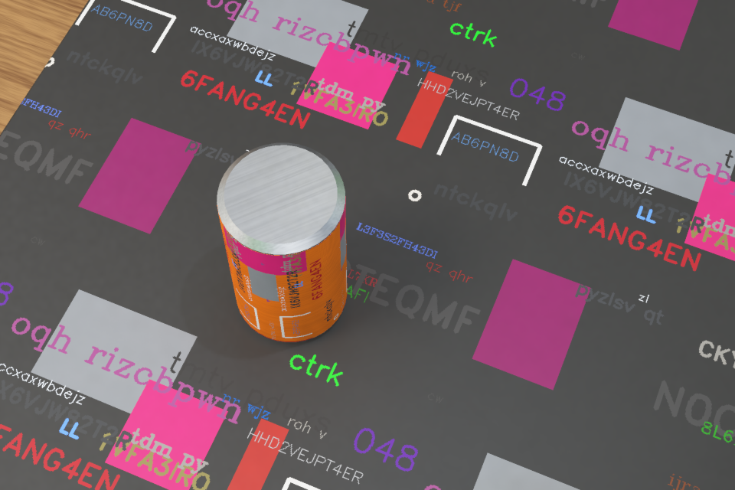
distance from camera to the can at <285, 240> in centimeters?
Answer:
roughly 62.1 centimeters
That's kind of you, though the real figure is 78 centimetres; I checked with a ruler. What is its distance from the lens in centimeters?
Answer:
78 centimeters
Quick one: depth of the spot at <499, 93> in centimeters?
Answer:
roughly 101.6 centimeters
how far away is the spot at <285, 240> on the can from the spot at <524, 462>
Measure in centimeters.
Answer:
roughly 24.4 centimeters
